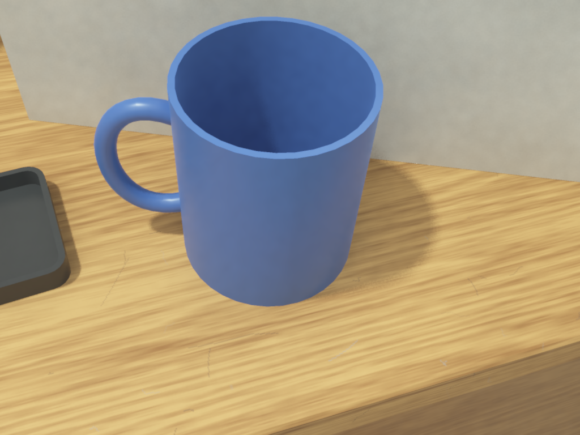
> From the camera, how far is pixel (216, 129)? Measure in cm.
approx. 33.1 cm
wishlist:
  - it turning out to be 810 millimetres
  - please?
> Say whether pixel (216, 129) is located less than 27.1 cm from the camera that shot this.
no
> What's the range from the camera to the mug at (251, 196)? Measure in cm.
approx. 25.9 cm
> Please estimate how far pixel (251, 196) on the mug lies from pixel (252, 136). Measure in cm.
approx. 9.6 cm
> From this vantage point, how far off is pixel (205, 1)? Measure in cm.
approx. 31.8 cm
